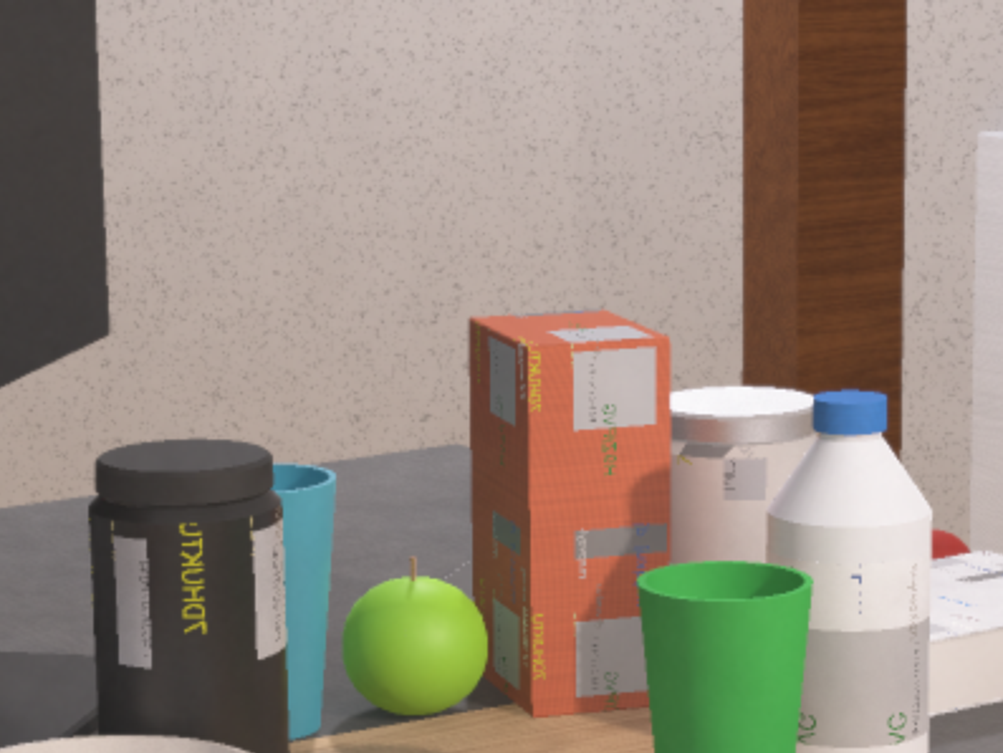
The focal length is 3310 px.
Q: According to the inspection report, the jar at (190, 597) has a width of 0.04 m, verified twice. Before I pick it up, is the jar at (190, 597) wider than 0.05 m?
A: No.
